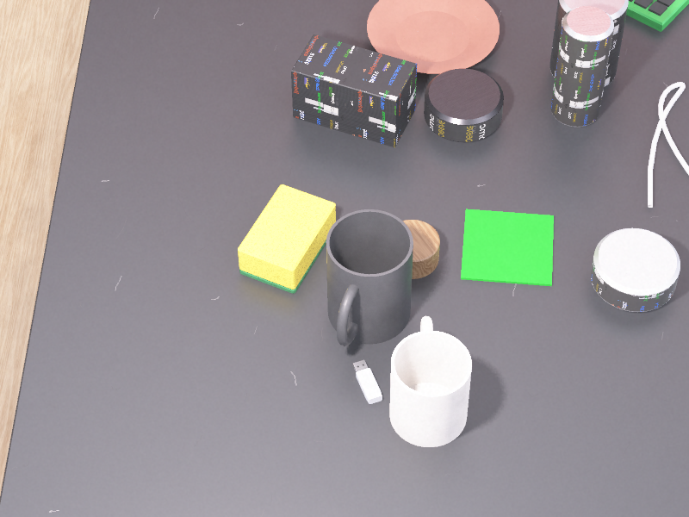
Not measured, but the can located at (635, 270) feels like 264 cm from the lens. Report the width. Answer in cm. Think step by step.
Depth ≈ 155.3 cm
Edges: (592, 260), (677, 279)
Apparent span = √((677 - 592)² + (279 - 260)²) = 87 px
Focal length ≈ 1590 px
True span = depth · apparent span / focal length = 155.3 · 87 / 1590 = 8.5 cm
